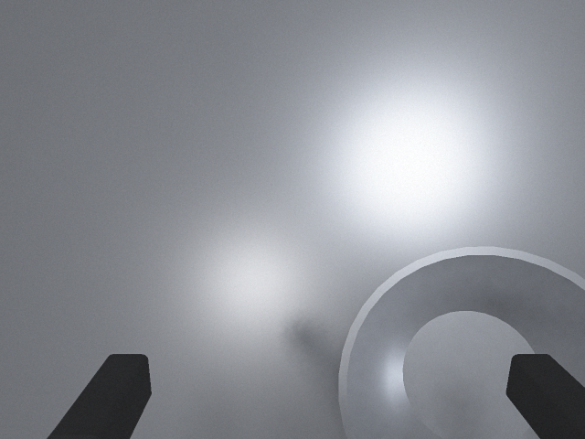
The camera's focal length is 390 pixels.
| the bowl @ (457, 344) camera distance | 16.2 cm |
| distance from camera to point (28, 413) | 20 cm |
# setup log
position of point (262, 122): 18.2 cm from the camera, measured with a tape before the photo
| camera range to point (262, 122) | 18.2 cm |
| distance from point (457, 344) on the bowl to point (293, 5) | 16.5 cm |
